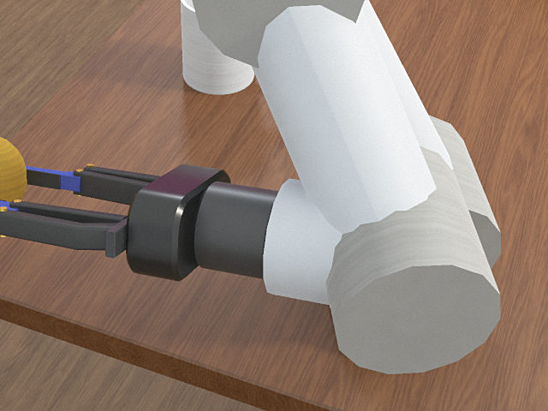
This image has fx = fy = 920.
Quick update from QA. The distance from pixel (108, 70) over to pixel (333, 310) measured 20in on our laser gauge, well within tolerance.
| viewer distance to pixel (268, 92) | 19.4in |
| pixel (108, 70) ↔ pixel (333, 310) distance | 20in |
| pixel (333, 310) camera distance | 18.9in |
